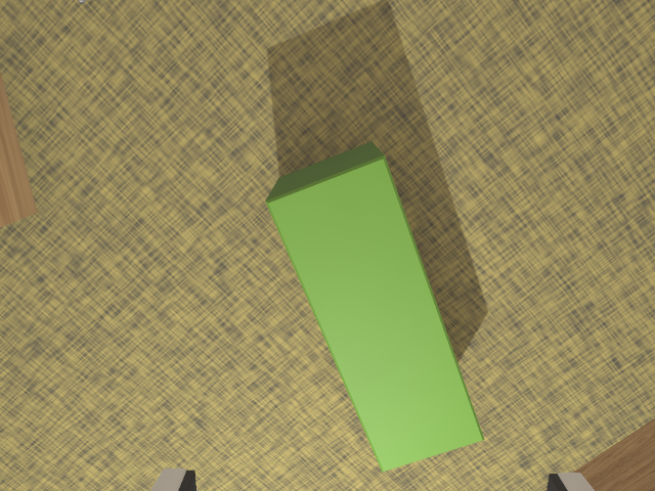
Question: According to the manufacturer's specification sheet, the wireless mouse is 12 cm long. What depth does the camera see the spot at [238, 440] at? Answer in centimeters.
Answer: 34.8 cm.

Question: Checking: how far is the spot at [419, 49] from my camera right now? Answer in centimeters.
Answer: 27.4 cm, roughly.

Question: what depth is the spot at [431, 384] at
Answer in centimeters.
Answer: 25.5 cm or so.

